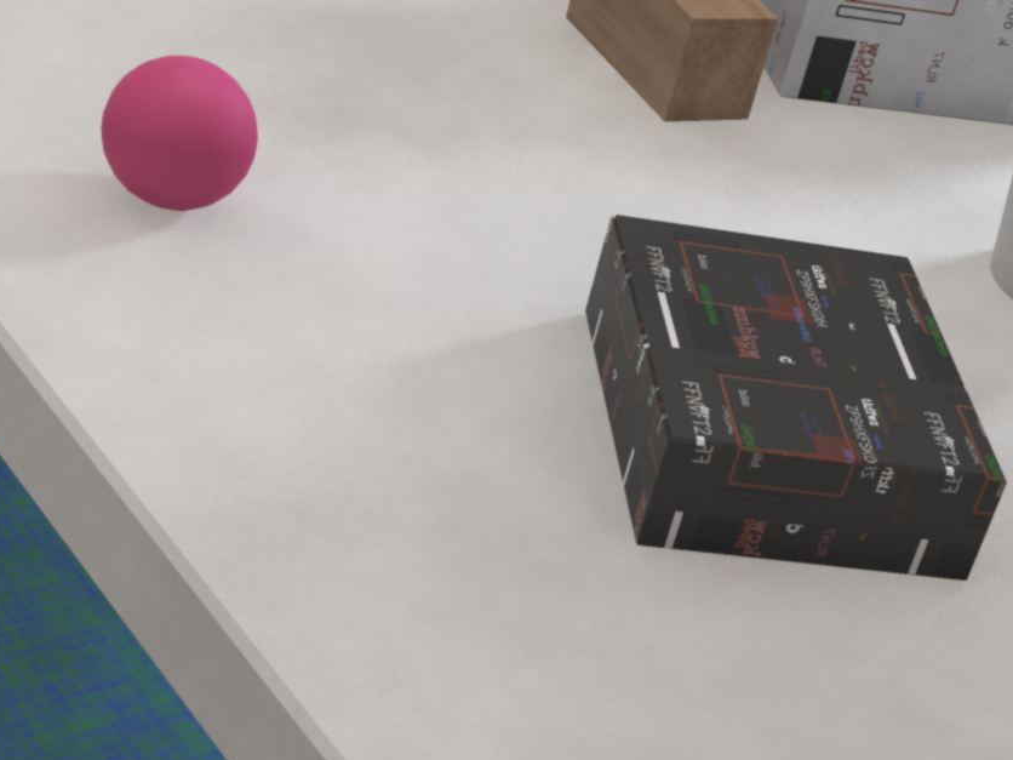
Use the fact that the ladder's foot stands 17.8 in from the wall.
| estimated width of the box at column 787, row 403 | 3.4 in. |
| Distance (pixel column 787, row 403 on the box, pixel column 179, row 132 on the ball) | 6.1 in. |
